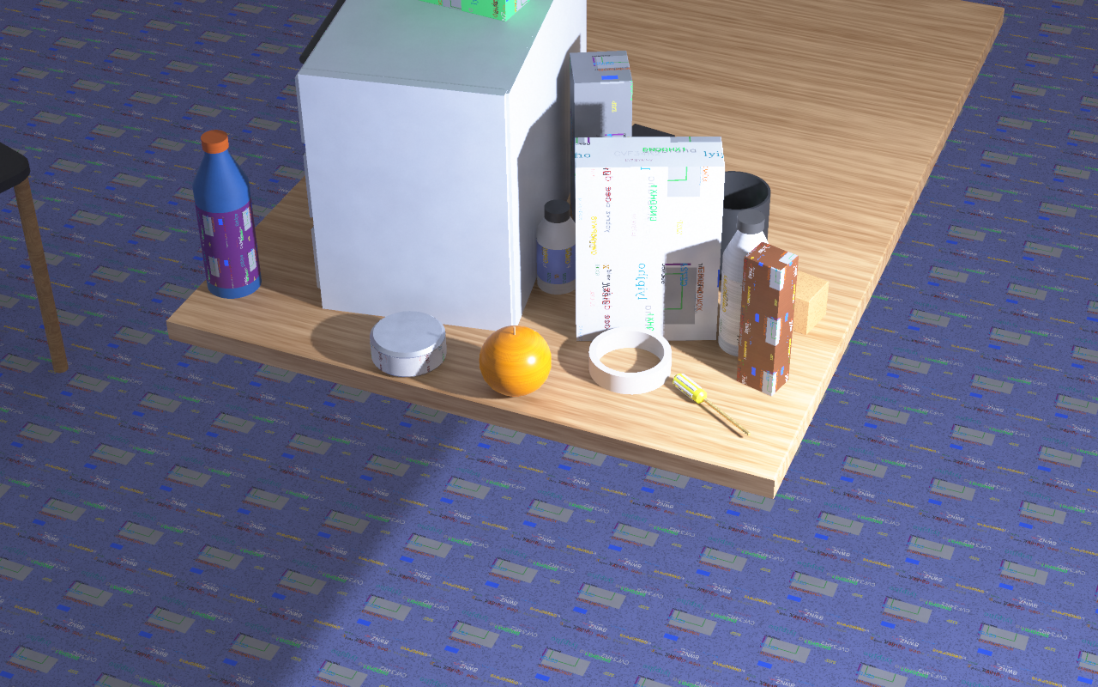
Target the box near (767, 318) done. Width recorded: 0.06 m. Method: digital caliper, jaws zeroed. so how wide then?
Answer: 0.06 m.
